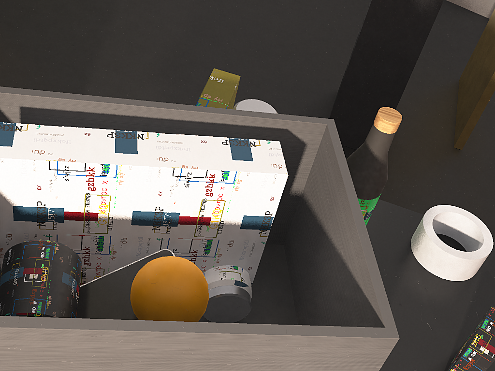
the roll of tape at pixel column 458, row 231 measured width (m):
0.1
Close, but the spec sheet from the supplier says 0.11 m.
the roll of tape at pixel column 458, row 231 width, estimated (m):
0.11
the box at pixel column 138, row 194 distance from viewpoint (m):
0.765
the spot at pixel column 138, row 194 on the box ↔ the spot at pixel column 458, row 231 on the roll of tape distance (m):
0.582
